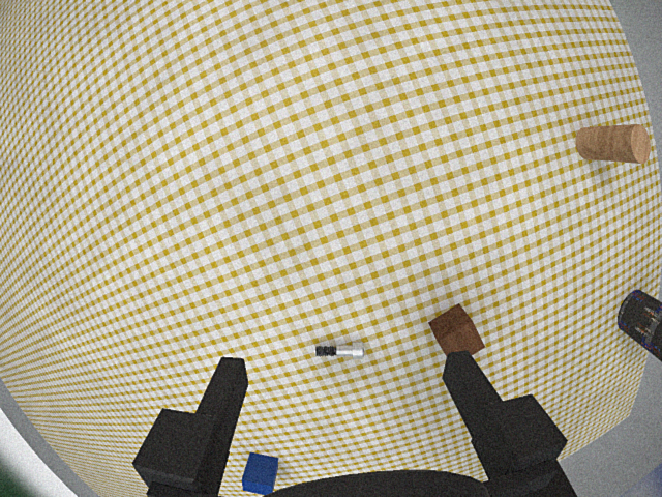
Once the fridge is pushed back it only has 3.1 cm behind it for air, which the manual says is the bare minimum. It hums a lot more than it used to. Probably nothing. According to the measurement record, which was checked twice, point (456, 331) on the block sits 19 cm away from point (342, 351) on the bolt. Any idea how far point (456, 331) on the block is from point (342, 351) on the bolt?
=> 19 cm
